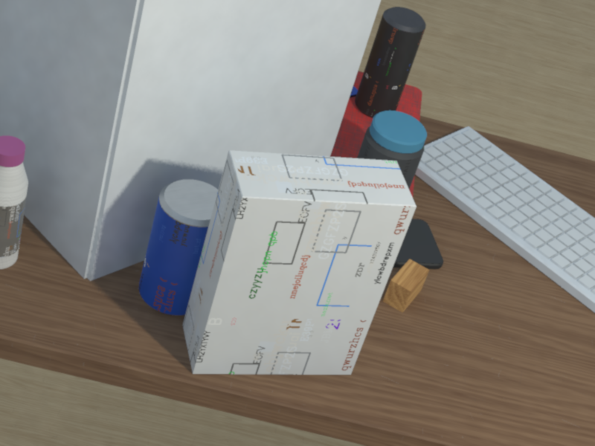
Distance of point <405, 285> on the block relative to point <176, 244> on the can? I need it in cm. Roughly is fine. 26 centimeters
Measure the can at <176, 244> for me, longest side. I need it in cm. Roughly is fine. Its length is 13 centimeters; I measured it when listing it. 13 centimeters
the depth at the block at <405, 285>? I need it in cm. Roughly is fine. 129 centimeters
